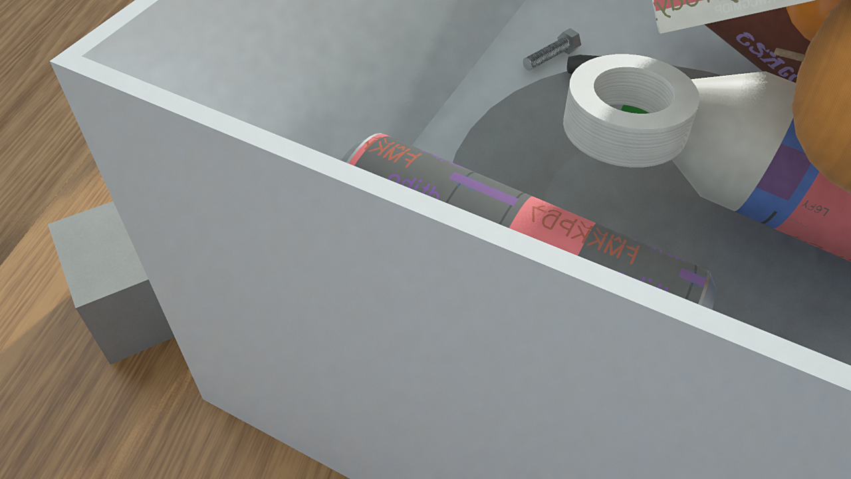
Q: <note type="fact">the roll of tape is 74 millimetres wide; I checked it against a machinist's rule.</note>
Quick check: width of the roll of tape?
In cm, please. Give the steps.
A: Physical span ≈ 7.4 cm (from the question)
No estimate is needed, so the answer is 7.4 cm.
